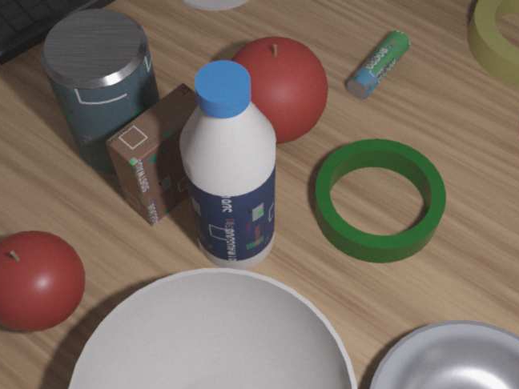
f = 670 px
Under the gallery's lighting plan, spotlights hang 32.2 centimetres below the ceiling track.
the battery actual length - 7.3 centimetres
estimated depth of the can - 44.1 centimetres
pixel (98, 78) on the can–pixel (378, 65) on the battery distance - 24.3 centimetres
